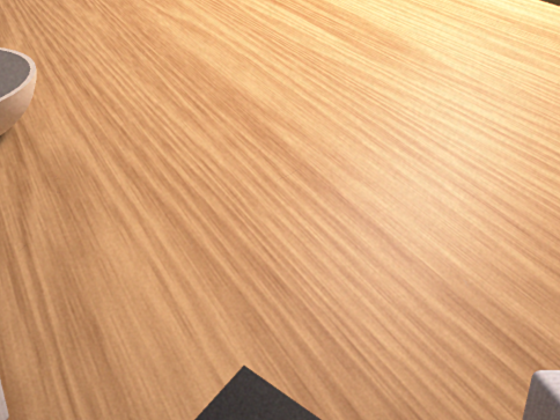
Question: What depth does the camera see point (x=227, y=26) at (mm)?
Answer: 415 millimeters

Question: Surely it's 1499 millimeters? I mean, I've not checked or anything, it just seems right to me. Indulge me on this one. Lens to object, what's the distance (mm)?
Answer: 415 millimeters

